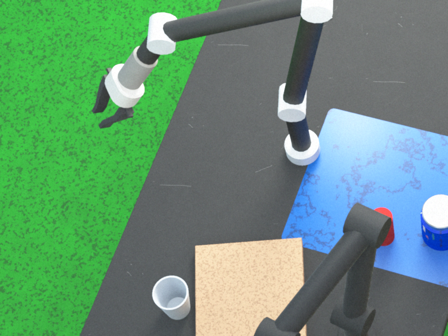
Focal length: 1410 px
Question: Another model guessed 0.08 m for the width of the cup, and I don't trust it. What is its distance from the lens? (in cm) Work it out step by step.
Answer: Real size ≈ 8.4 cm
Edge pixels: (158, 281), (189, 311)
Size in the image = sqrt((189 - 158)^2 + (311 - 281)^2) = 43 px
Distance = focal length * real size / size in the image = 1410 * 8.4 / 43 = 275.4 cm
